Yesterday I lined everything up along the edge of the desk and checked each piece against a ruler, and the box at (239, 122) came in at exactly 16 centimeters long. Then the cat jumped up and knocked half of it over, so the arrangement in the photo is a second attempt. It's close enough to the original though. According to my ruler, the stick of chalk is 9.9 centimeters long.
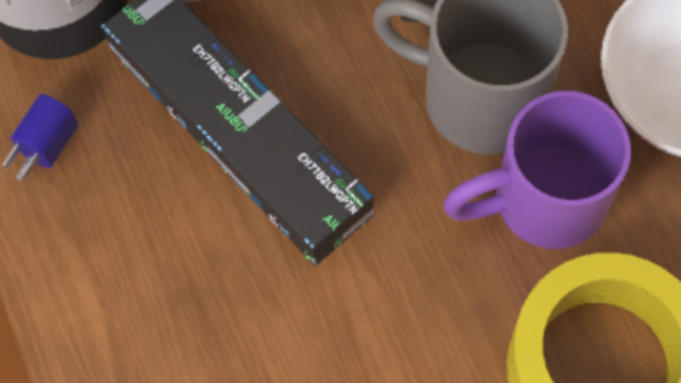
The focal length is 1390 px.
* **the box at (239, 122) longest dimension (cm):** 16
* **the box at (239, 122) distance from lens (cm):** 67
